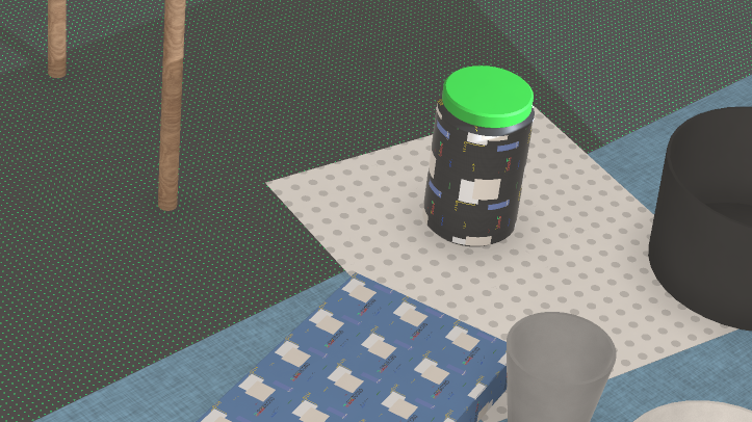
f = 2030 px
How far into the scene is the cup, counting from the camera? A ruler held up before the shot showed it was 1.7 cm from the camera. Roughly 1.7 m. The 1.7 cm figure must have the wrong number or unit.
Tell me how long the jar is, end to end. 0.17 m
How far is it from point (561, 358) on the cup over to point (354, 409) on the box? 0.18 m
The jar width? 0.09 m
